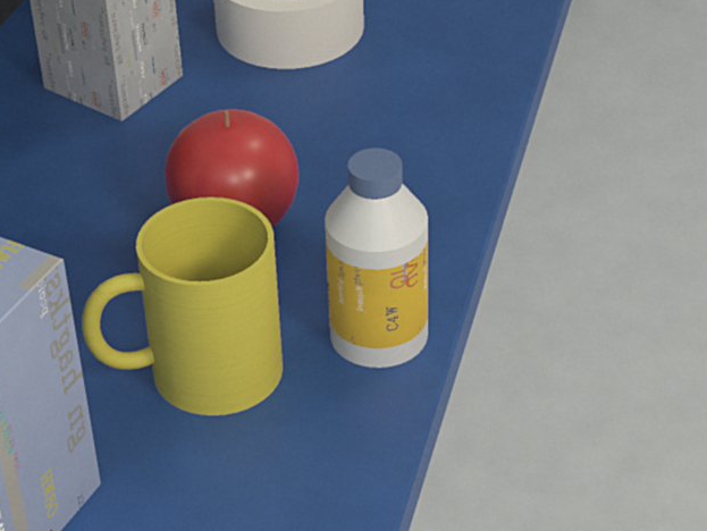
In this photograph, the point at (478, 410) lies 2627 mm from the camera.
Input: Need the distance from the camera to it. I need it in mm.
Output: 2627 mm
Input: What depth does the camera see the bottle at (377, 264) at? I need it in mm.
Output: around 1223 mm
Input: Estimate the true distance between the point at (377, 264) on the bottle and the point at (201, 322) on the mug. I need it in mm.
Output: around 121 mm
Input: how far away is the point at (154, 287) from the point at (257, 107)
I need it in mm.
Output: around 357 mm
